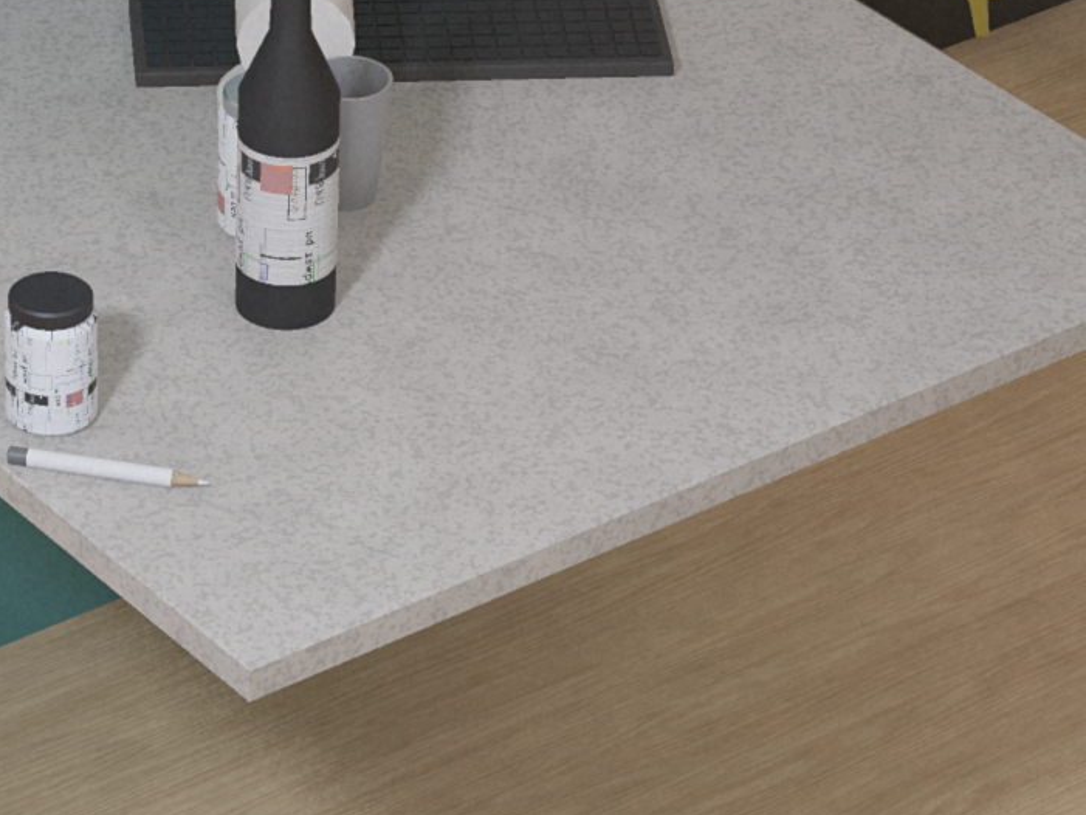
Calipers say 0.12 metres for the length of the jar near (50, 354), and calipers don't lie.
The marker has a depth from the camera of 4.19 metres.
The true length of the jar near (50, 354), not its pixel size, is 0.12 metres.
